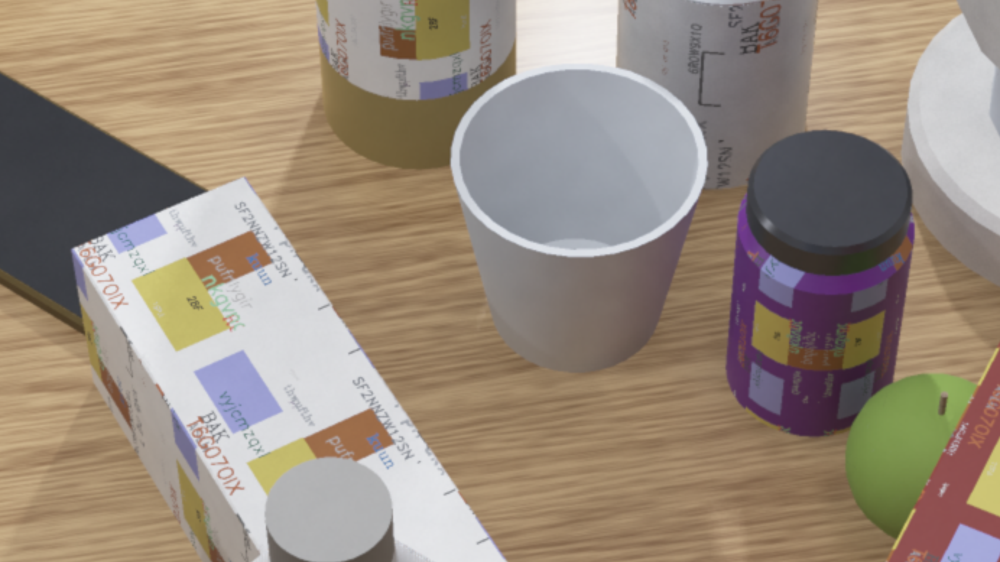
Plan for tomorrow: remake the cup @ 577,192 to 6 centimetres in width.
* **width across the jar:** 5.9 centimetres
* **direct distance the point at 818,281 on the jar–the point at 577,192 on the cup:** 13.8 centimetres
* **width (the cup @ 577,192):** 8.3 centimetres
